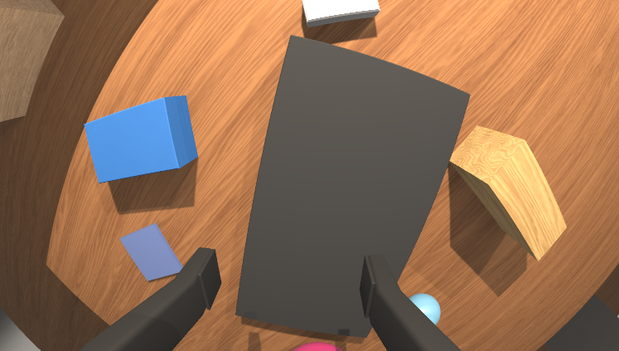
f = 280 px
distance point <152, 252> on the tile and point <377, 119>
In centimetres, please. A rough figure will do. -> roughly 25 centimeters
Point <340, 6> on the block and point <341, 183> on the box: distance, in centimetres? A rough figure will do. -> roughly 13 centimeters
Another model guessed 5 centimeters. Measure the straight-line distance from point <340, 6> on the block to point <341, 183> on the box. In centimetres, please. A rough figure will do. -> roughly 13 centimeters
